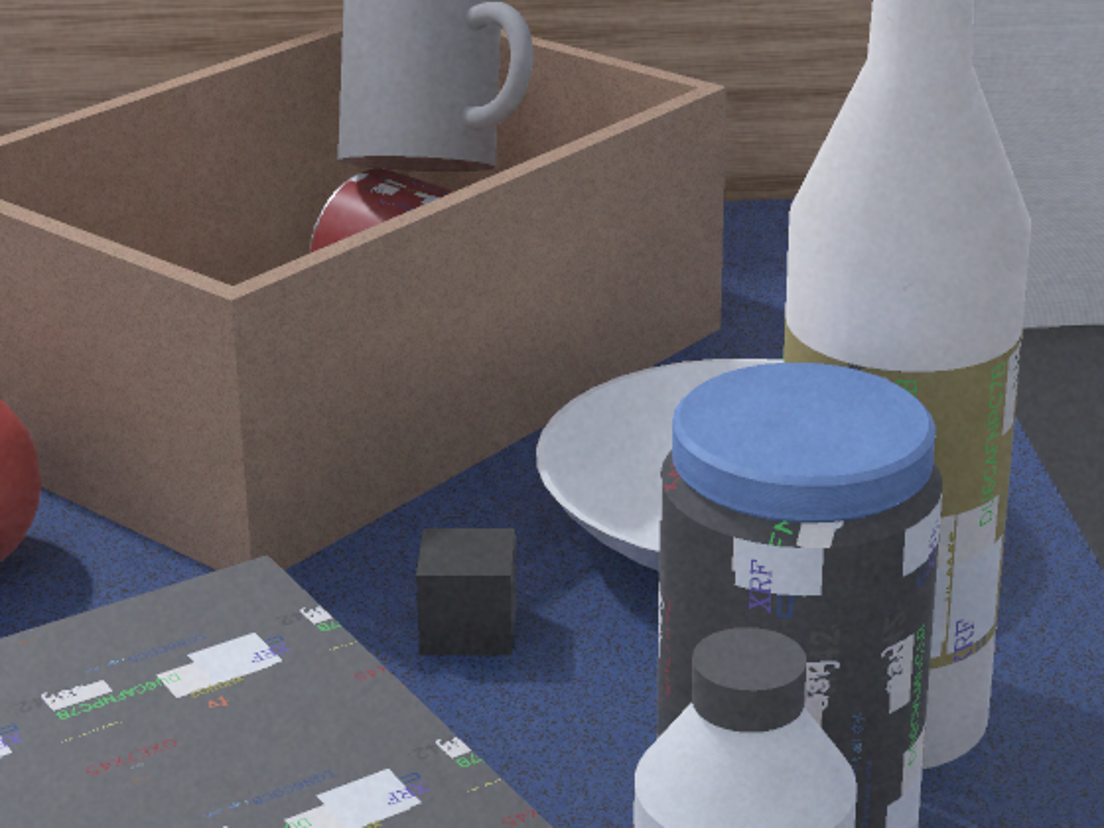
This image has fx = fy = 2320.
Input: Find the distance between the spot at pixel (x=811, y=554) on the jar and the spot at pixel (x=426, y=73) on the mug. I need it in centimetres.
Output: 42.4
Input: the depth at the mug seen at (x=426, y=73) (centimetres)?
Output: 101.1
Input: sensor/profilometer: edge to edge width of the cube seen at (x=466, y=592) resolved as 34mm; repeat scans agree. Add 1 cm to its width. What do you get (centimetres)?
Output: 4.4
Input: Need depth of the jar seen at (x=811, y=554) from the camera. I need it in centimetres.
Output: 62.9
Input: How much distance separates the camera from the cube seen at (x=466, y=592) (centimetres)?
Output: 80.1
